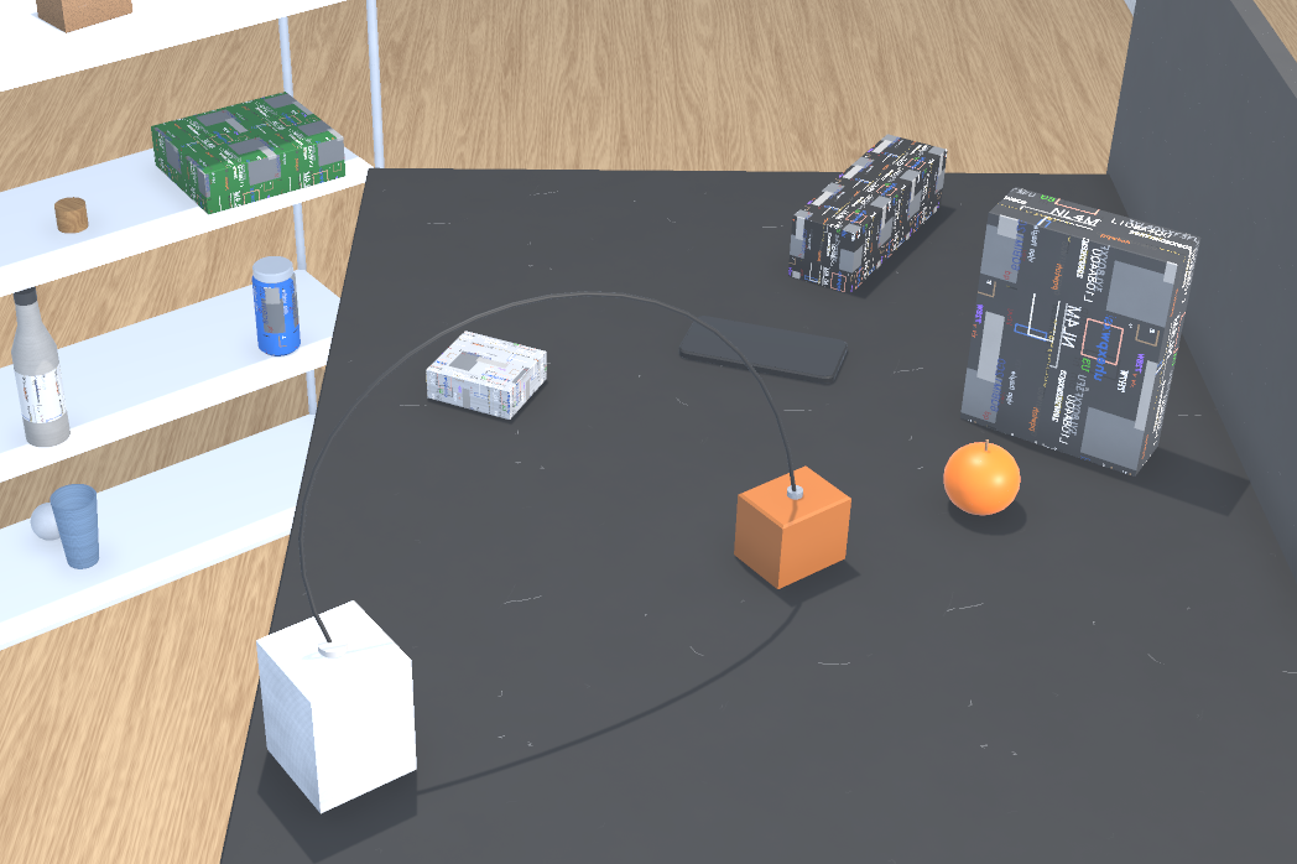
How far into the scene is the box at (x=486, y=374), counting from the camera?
181 centimeters

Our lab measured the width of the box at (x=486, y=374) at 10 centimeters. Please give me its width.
10 centimeters

